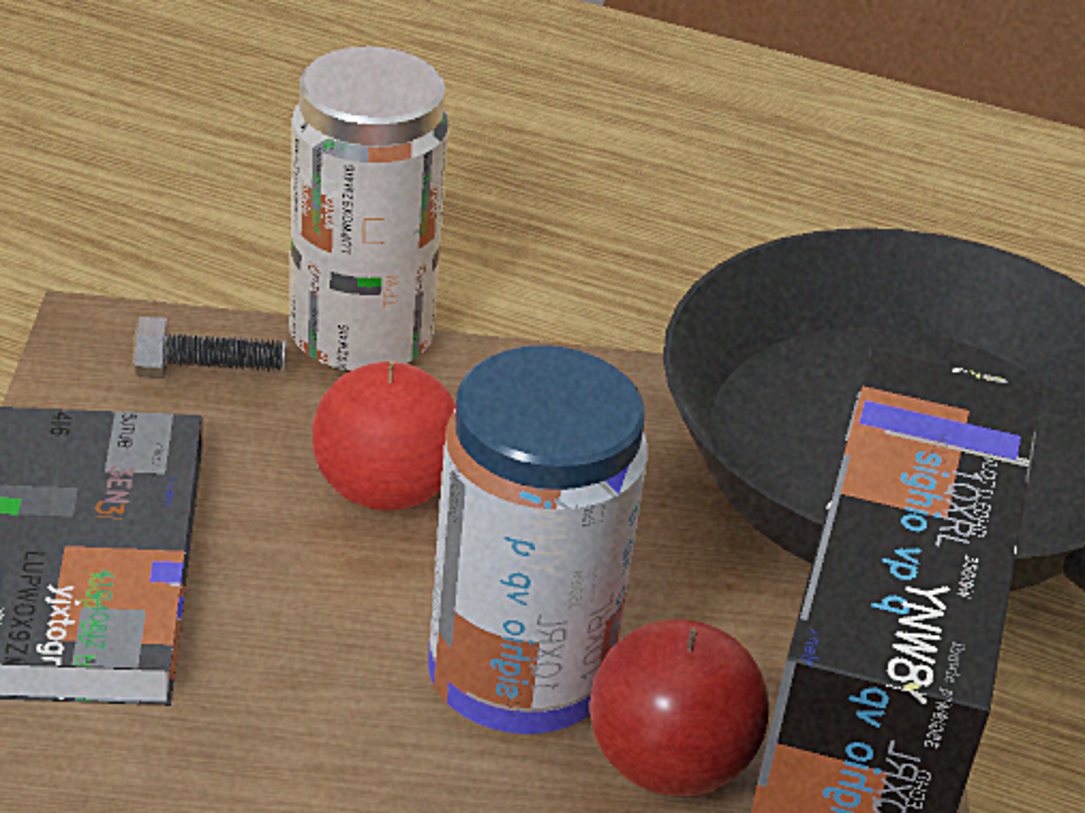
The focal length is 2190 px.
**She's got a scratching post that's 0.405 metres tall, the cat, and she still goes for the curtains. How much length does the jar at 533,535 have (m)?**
The longest visible dimension of the jar at 533,535 is 0.155 meters.

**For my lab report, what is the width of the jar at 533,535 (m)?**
Edge to edge, the jar at 533,535 spans 0.073 meters.

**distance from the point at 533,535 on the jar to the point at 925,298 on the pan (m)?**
The distance from the point at 533,535 on the jar to the point at 925,298 on the pan is 0.371 meters.

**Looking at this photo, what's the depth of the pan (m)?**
In camera coordinates, the pan has a depth of 1.085 meters.

